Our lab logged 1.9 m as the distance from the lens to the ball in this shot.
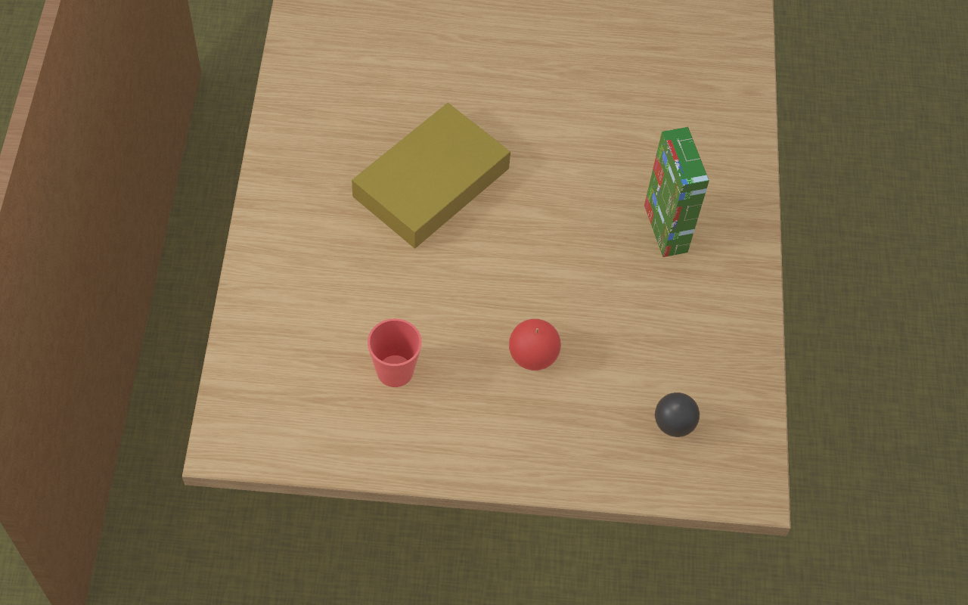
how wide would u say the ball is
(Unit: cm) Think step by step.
Depth ~ 190.0 cm (given)
Opposite edges: (655, 414), (699, 414)
Apparent size = 699 - 655 = 44 px
Focal length ~ 1500 px
Actual size = depth * apparent size / focal length = 190.0 * 44 / 1500 = 5.6 cm
